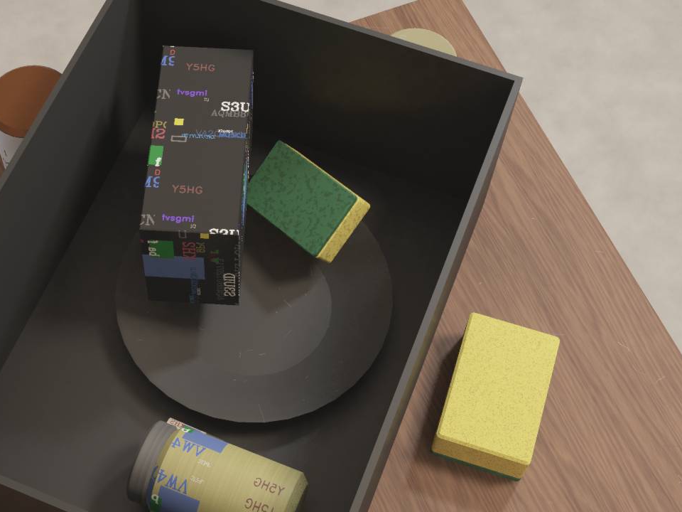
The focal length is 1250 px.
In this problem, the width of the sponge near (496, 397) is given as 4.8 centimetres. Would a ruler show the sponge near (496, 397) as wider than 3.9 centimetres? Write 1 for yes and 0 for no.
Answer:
1
